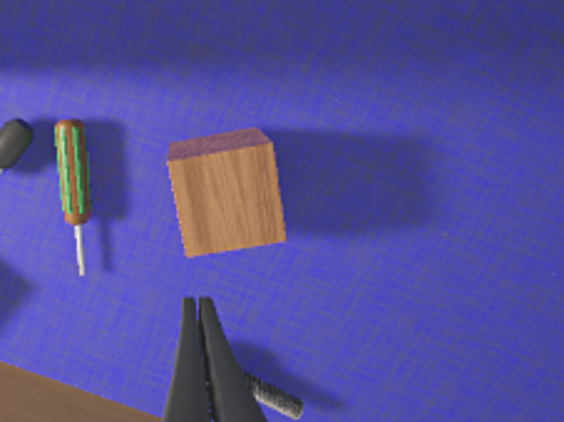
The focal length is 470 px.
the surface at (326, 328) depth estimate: 40.4 cm
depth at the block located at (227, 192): 28.5 cm
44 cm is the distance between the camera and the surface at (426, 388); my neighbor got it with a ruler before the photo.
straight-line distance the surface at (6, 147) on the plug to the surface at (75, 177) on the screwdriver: 5.2 cm
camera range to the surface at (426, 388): 44 cm
